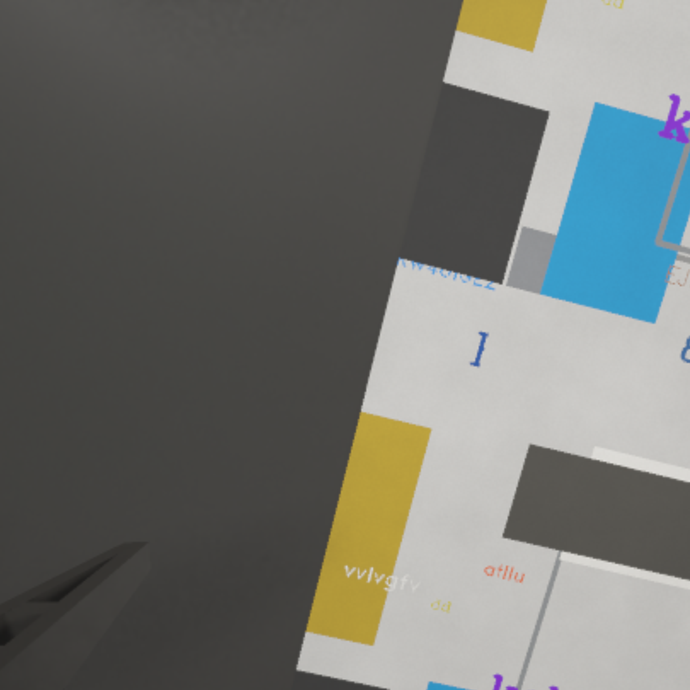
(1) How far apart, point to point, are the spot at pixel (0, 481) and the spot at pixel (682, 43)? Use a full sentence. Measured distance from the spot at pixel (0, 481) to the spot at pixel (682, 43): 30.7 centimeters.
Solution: Measured in 3D, the distance from the spot at pixel (0, 481) to the spot at pixel (682, 43) is 30.7 centimeters.
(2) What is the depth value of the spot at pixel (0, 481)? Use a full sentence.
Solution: Measured from the camera, the spot at pixel (0, 481) is 24.3 centimeters away.
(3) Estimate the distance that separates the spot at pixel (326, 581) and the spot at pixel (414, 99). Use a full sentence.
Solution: From the spot at pixel (326, 581) to the spot at pixel (414, 99) it is 19.1 centimeters.
